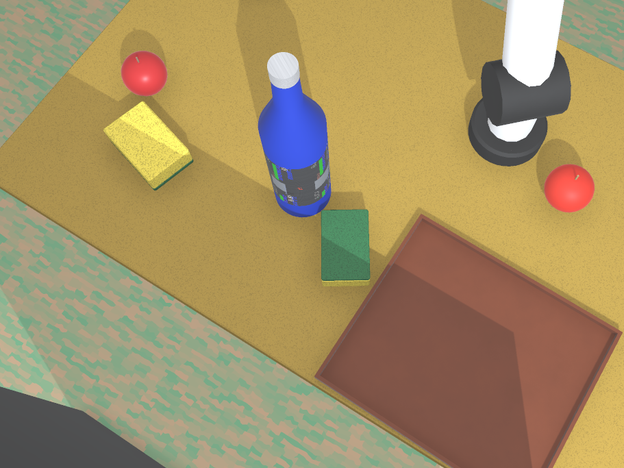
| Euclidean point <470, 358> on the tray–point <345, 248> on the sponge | 8.1 inches |
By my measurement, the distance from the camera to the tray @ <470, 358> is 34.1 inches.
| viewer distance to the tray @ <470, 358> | 34.1 inches |
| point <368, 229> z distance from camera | 35.4 inches |
